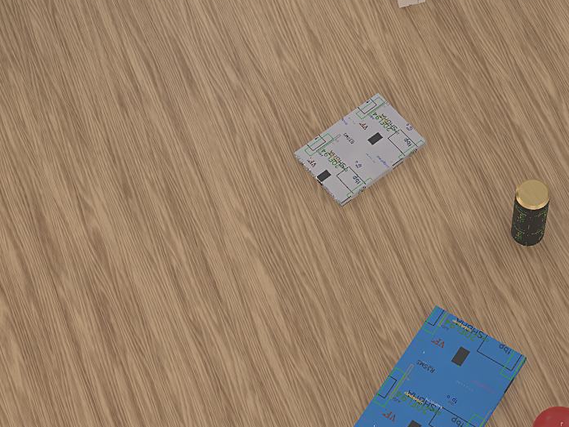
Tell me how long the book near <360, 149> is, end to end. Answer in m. approximately 0.18 m
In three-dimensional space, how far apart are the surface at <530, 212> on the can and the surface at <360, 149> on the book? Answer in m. approximately 0.33 m
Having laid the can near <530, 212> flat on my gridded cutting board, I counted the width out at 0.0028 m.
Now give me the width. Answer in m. I think there's been a mix-up: it looks like 0.05 m, not 0.0028 m.
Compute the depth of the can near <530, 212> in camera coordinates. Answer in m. approximately 2.36 m
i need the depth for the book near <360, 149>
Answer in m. approximately 2.54 m
